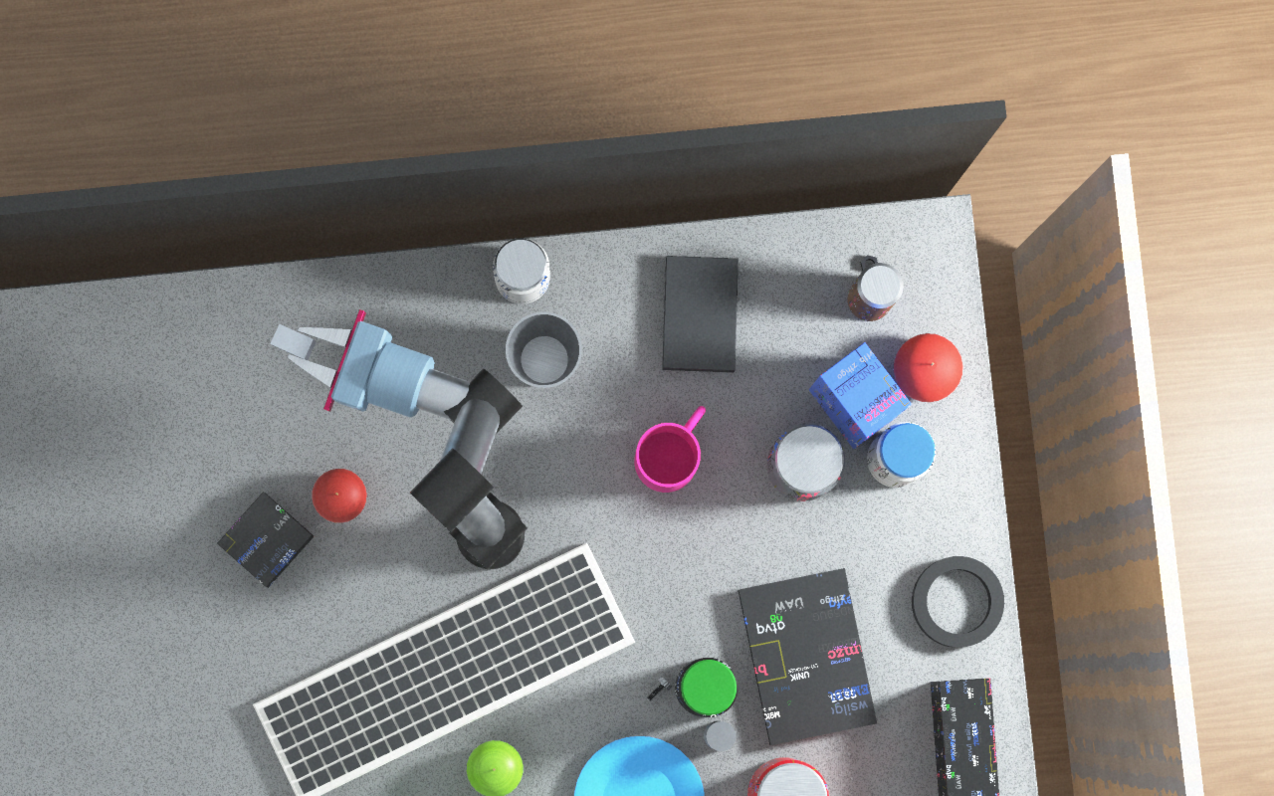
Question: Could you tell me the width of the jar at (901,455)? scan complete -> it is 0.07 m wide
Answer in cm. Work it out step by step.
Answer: True span ≈ 7.0 cm, as given
No estimate is needed, so the answer is 7.0 cm.
